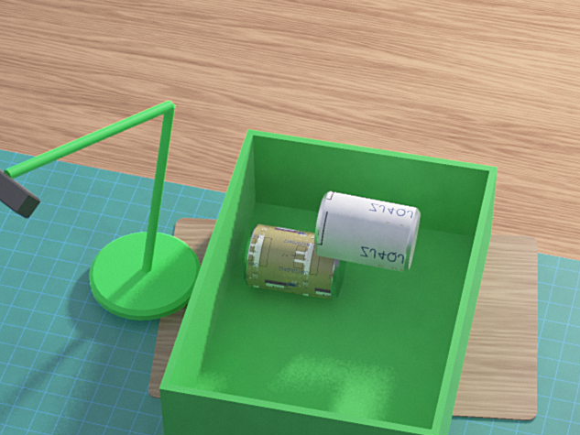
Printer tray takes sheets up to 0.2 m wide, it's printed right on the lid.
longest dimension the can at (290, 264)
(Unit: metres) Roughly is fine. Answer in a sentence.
It's about 0.1 m long.
